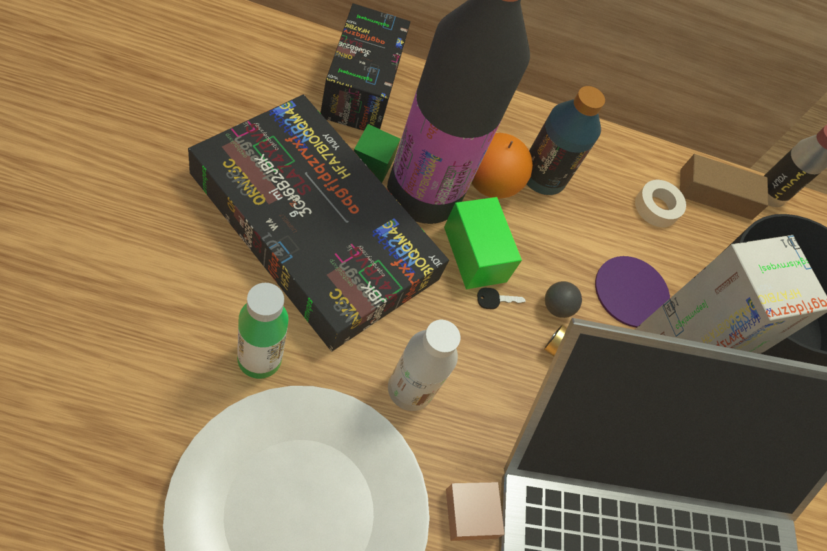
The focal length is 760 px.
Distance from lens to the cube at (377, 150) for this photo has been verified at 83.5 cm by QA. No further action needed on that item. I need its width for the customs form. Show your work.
Distance from the camera = 83.5 cm, as given
Opposite edges: (357, 143), (393, 161)
Size in pixels = √((393 - 357)² + (161 - 143)²) = 40 px
Physical size = distance from the camera · size in pixels / focal length = 83.5 · 40 / 760 = 4.4 cm
